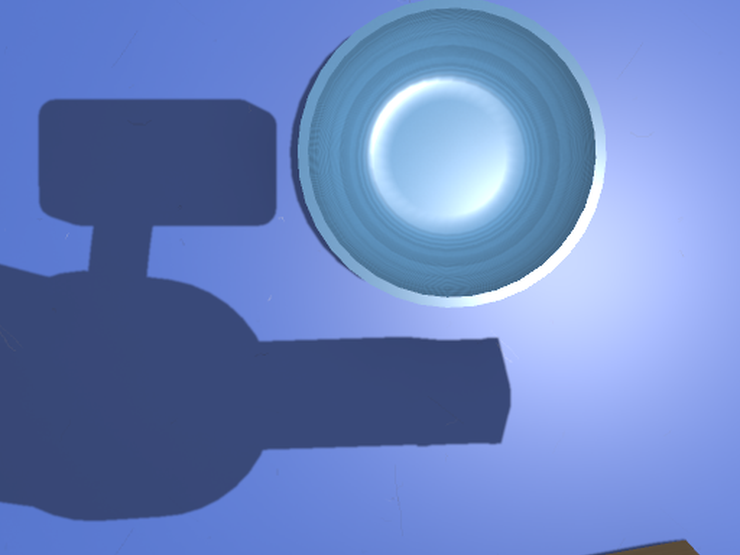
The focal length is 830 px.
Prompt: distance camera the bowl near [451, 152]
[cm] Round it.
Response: 25

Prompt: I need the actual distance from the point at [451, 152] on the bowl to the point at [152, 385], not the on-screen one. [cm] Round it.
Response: 12

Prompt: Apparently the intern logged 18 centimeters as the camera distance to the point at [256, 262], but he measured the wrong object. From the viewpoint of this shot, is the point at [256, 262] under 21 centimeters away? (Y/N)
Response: N.

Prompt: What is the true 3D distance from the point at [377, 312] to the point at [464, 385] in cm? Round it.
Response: 4

